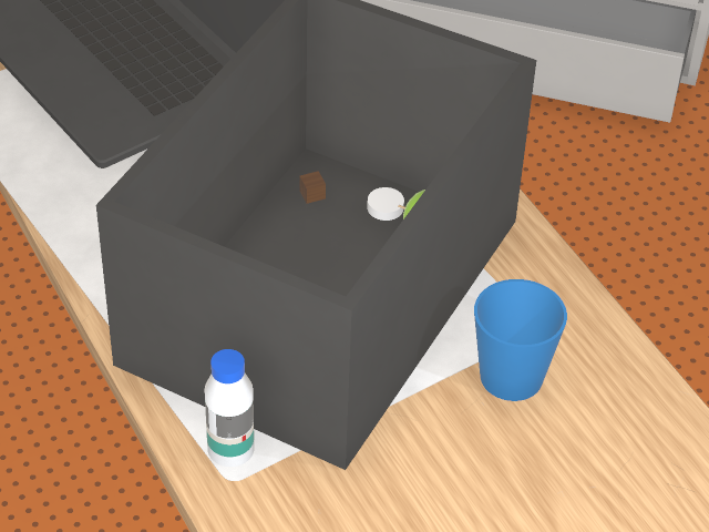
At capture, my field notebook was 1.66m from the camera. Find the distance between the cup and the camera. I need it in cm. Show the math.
Real size ≈ 11.5 cm
Endpoints: (520, 279), (520, 399)
Size in the image = 399 - 279 = 120 px
Focal length ≈ 1770 px
Distance from the camera = focal length × real size / size in the image = 1770 × 11.5 / 120 = 169.6 cm
